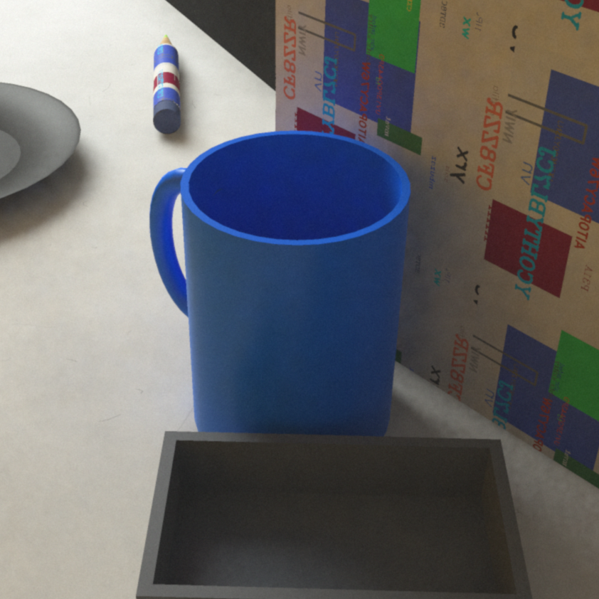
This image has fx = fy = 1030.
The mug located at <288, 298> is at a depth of 358 mm.
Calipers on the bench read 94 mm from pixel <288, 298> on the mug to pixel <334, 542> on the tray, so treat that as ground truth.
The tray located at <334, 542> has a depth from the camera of 380 mm.
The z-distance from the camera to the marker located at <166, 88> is 665 mm.
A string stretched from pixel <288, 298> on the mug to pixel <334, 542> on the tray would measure 94 mm.
